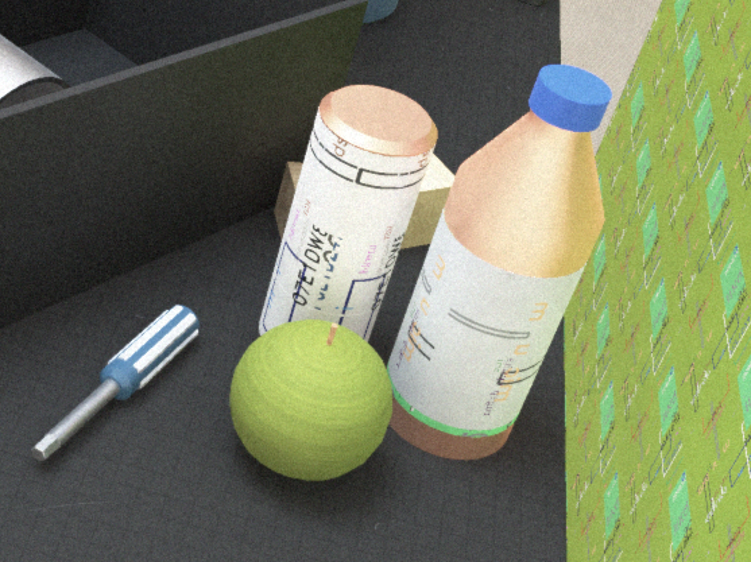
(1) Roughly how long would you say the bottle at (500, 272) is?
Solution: Approximately 188 millimetres.
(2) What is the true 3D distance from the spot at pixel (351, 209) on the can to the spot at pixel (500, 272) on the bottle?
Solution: Straight line: 71 millimetres.
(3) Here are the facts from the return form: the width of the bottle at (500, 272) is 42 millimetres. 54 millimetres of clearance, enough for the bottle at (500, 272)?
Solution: yep
